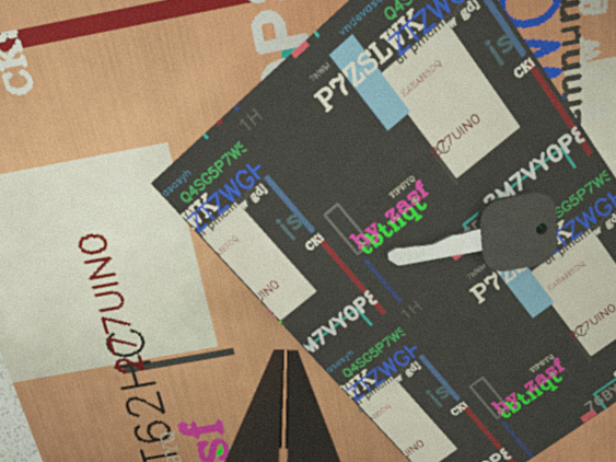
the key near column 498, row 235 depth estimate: 5.2 inches.
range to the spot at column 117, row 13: 5.1 inches.
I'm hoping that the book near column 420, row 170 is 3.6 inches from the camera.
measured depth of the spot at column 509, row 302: 5.5 inches.
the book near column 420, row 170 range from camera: 5 inches.
